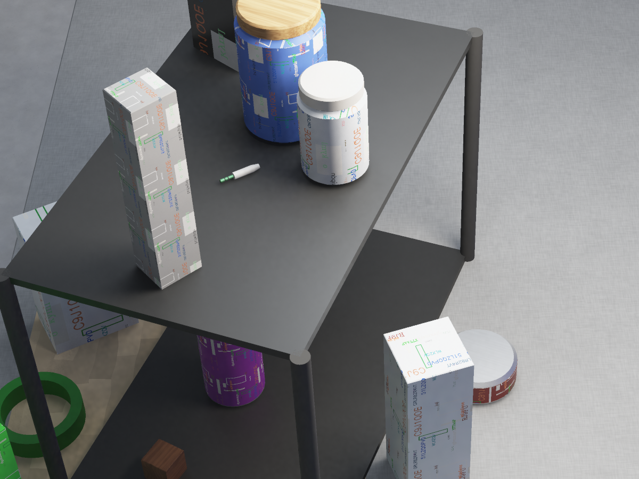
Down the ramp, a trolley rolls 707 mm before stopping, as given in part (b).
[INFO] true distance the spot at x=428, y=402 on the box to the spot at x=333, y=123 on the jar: 287 mm.
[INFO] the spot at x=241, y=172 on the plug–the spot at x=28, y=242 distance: 206 mm.
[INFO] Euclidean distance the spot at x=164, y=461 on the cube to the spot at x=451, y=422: 302 mm.
